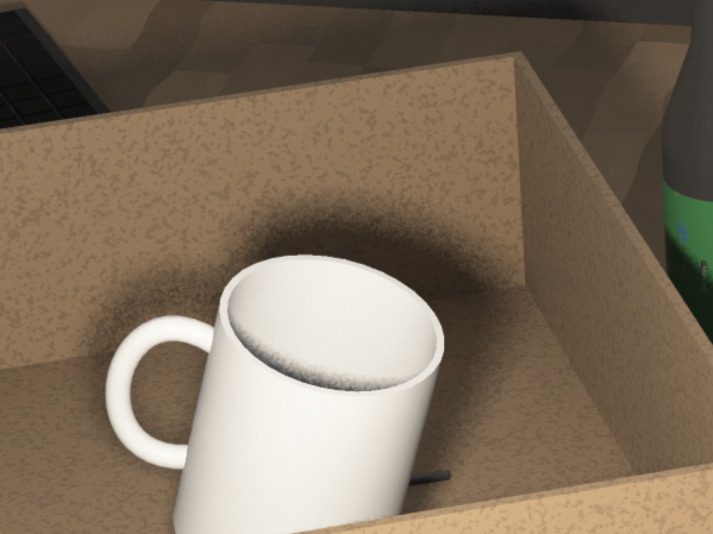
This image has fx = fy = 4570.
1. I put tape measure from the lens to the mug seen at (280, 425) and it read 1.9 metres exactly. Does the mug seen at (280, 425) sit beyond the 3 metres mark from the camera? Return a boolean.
False
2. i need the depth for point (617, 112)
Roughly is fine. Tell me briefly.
It's 2.5 metres away.
